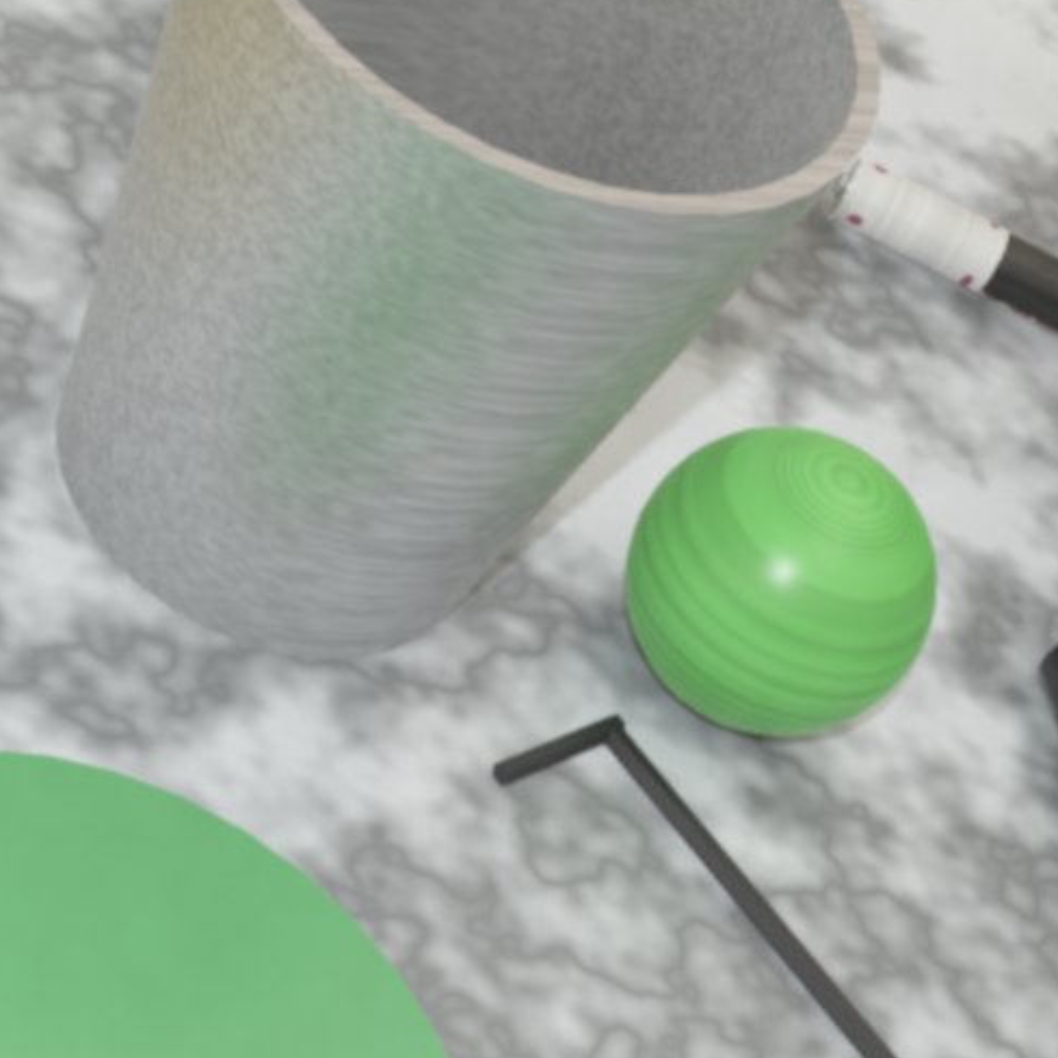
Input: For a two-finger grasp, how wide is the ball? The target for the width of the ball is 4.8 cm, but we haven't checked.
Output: Edge to edge, the ball spans 3.9 cm.
